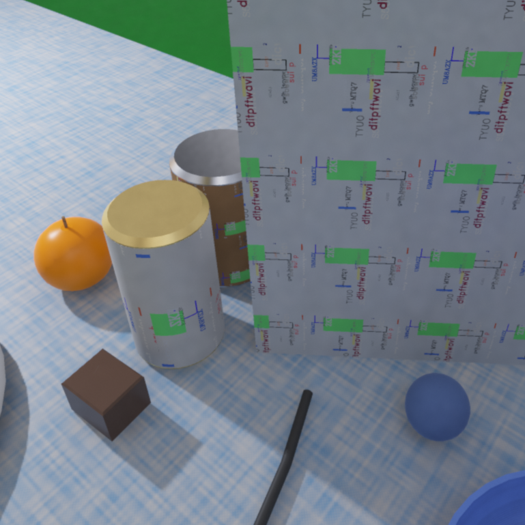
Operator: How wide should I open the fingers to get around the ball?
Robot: 1.5 inches.
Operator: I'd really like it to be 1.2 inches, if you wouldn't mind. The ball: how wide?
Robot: 1.5 inches.
